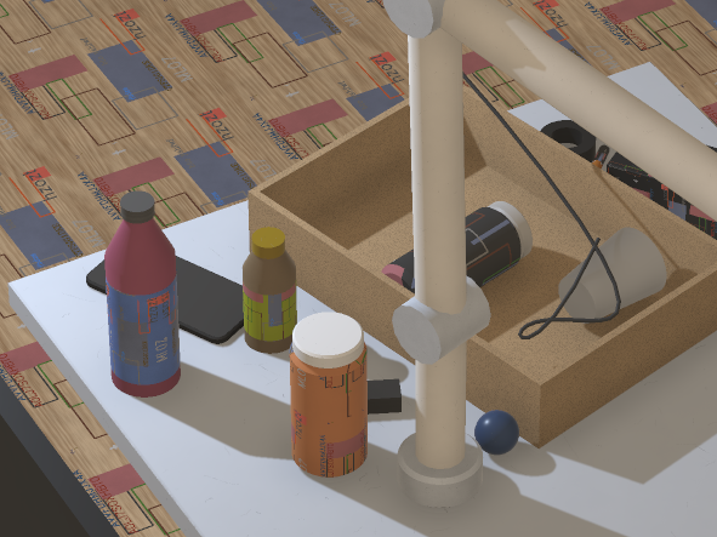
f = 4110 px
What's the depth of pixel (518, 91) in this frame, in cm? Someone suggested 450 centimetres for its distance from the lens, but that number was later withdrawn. Depth: 538 centimetres.
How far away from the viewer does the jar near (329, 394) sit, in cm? Somewhere near 356 centimetres.
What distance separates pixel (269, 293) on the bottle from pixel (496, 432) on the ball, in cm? It's about 25 centimetres.
